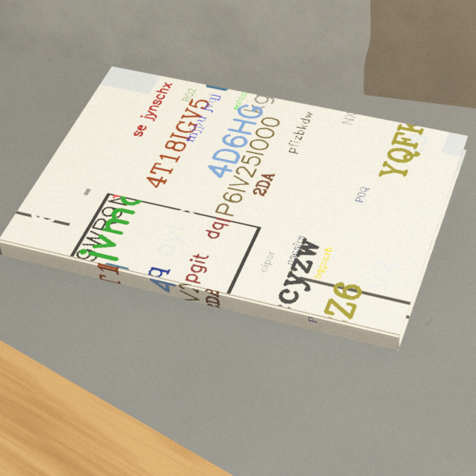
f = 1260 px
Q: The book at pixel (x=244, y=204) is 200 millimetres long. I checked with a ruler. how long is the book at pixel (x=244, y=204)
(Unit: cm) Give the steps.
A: Real size ≈ 20.0 cm, as given
Answer: 20.0 cm
